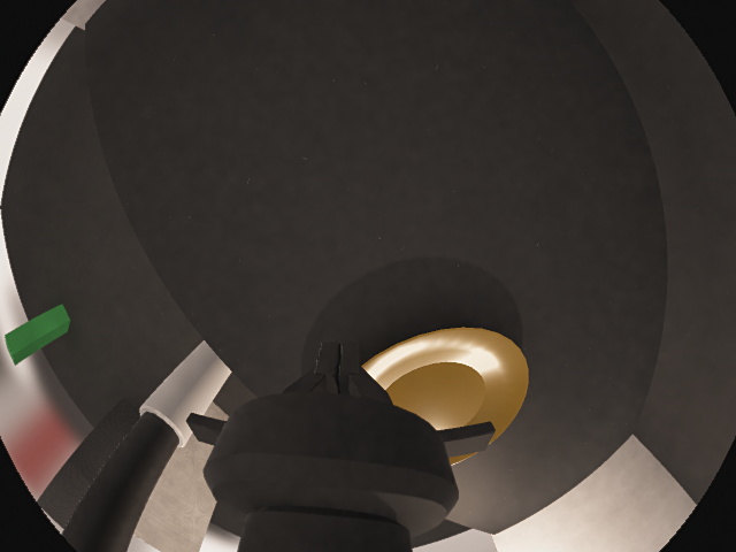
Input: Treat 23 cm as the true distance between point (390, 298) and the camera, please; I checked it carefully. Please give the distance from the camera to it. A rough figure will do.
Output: 23 cm
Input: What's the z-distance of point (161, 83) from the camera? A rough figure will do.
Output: Approximately 15 cm
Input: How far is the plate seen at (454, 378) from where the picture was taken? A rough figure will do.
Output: Approximately 26 cm
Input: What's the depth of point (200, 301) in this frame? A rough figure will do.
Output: Approximately 22 cm
